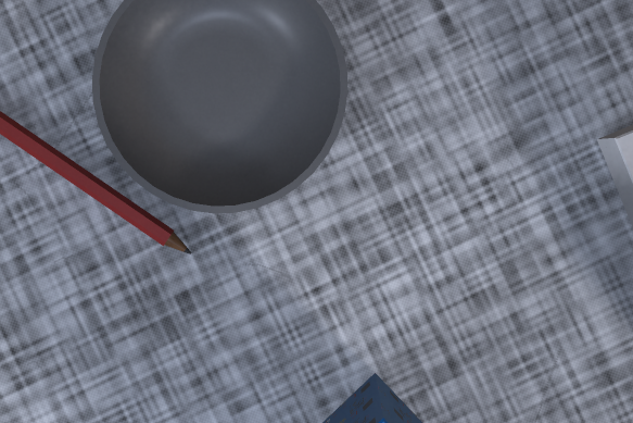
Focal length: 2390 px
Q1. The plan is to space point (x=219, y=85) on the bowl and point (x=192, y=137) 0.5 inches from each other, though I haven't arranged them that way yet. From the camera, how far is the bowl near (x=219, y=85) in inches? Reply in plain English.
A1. It's about 38.8 inches away.

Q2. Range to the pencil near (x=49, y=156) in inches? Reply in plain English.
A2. Maybe 38.7 inches.

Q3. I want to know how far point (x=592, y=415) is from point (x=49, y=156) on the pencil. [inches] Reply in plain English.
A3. Around 9.8 inches.

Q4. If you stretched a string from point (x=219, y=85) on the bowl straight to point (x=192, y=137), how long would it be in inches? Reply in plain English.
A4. Approximately 1 inch.

